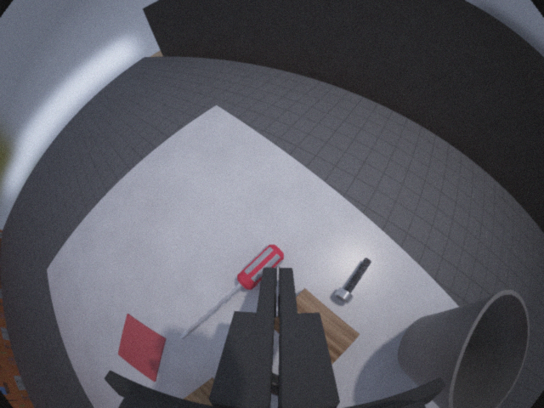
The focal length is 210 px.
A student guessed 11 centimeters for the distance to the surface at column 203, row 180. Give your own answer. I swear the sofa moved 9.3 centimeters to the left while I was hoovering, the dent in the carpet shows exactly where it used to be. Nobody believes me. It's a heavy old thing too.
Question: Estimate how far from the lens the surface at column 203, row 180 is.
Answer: 22.8 centimeters.

